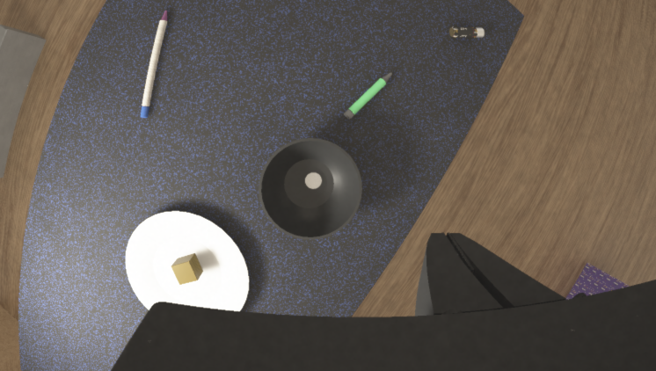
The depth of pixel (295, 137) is 38.8 cm.
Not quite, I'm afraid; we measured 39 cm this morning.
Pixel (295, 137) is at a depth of 39 cm.
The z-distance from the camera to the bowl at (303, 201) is 40.1 cm.
